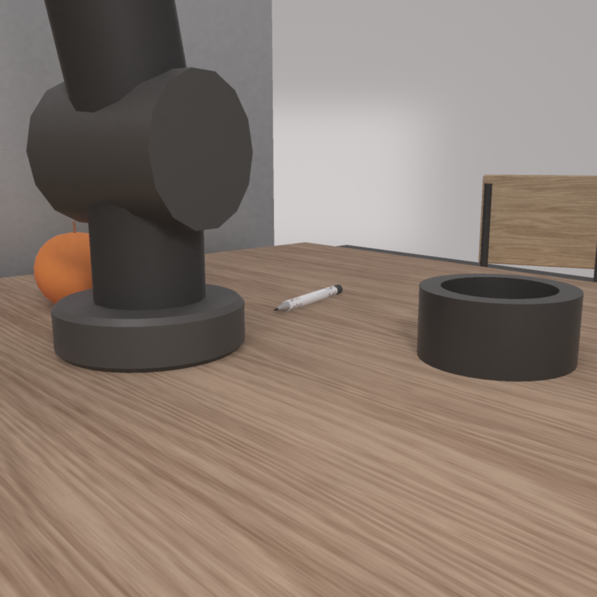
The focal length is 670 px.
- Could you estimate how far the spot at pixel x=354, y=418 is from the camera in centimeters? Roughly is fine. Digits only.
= 35
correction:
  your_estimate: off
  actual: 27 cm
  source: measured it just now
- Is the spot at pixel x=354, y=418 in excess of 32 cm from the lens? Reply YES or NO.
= NO.
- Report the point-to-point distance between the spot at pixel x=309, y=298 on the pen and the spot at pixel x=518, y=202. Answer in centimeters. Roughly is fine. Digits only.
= 148
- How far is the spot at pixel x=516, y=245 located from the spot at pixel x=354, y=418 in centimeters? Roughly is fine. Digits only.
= 167
